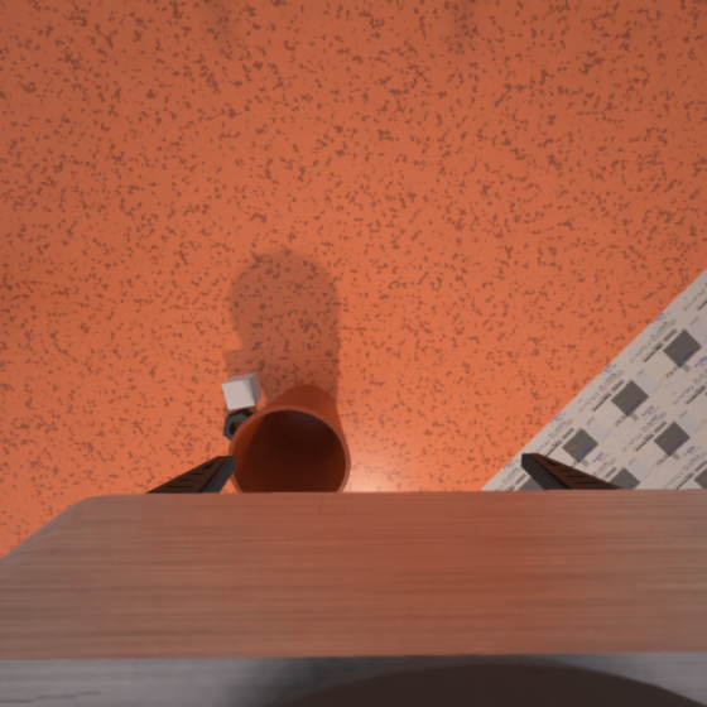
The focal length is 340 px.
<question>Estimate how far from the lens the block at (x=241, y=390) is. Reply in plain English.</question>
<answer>The z-distance from the camera to the block at (x=241, y=390) is 27.1cm.</answer>
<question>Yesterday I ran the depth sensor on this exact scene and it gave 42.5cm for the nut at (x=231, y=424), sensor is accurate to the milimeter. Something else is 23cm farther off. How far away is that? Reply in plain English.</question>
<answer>That comes to 65.5cm.</answer>
